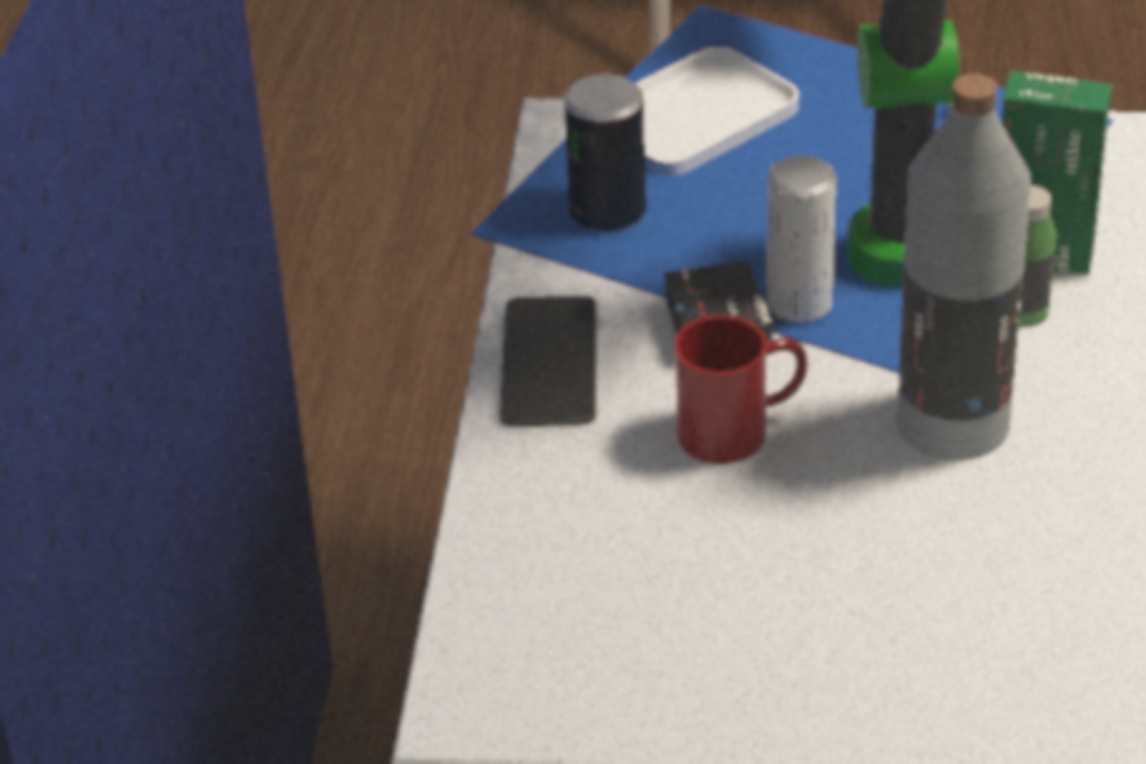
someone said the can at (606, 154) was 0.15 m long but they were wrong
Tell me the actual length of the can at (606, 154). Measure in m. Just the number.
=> 0.13
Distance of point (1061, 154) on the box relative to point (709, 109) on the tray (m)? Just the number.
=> 0.39
